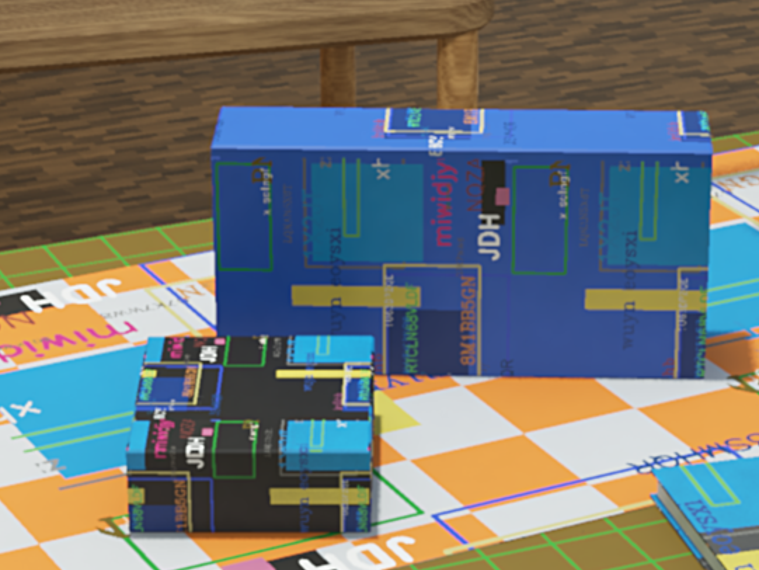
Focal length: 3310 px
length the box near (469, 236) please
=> 16.9 cm.
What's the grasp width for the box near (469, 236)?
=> 9.2 cm.
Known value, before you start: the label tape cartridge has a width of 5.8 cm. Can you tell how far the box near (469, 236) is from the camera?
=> 112.8 cm.
